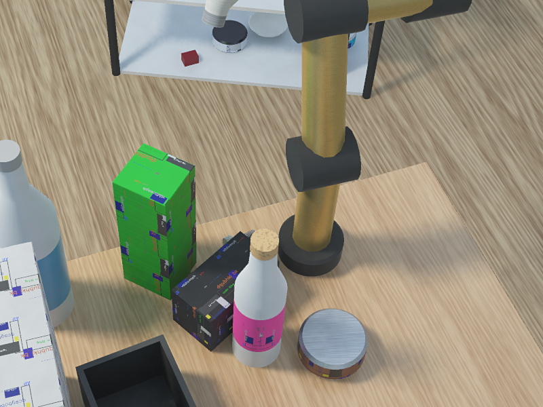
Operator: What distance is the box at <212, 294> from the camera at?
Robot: Looks like 1.194 m.
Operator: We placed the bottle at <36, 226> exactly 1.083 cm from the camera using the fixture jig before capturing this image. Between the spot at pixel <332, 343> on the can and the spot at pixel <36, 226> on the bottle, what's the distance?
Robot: Somewhere around 0.38 m.
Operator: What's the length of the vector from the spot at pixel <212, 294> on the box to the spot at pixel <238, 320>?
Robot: About 0.061 m, straight-line.
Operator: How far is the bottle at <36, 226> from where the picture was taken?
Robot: I think there's been a mix-up: it looks like 1.083 m, not 1.083 cm.
